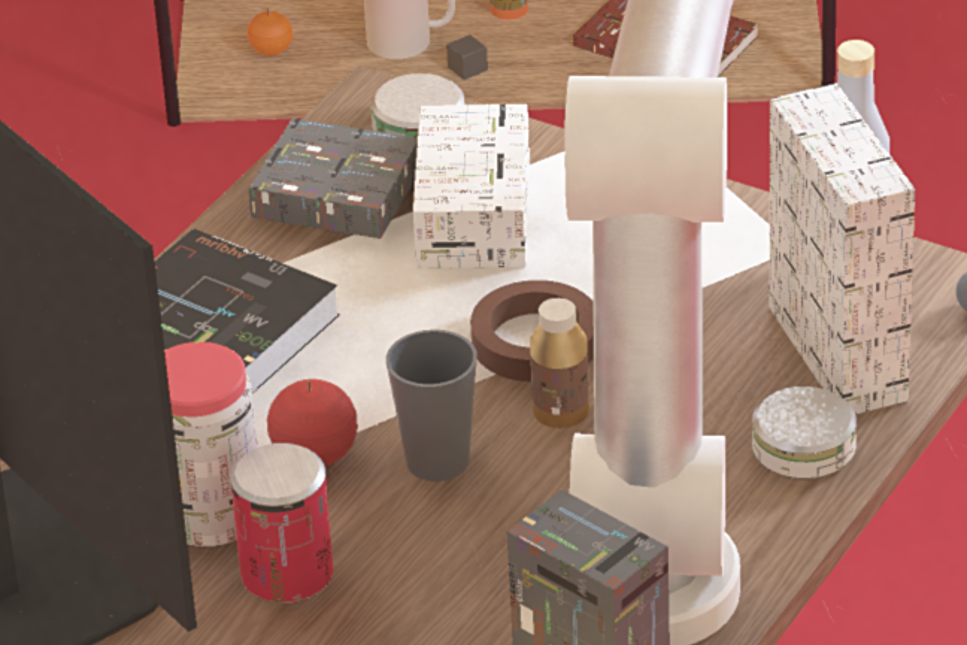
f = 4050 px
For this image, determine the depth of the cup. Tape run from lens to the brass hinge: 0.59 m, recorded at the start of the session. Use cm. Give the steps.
Actual size ≈ 6.3 cm
Edge pixels: (394, 405), (472, 405)
Apparent size = 472 - 394 = 78 px
Depth = focal length * actual size / apparent size = 4050 * 6.3 / 78 = 327.1 cm
